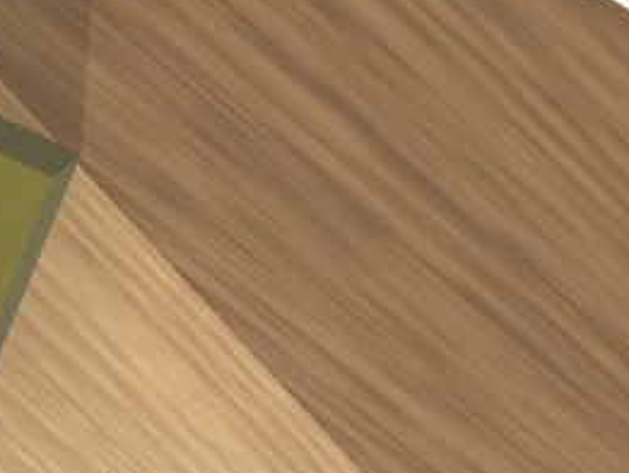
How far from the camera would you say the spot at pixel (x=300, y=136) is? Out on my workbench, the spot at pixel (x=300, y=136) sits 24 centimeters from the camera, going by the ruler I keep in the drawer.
24 centimeters

